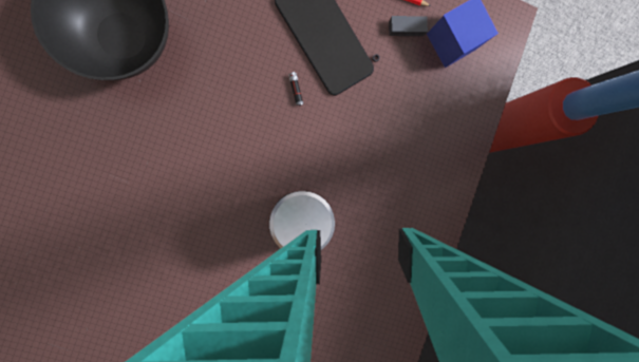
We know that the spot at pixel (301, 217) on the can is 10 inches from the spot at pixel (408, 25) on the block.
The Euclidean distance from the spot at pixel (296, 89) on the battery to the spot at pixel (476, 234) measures 19.3 inches.
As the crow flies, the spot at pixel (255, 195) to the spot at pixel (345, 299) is 6.2 inches.
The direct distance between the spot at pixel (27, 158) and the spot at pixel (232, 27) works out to 9.7 inches.
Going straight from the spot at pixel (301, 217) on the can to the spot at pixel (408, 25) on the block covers 10 inches.
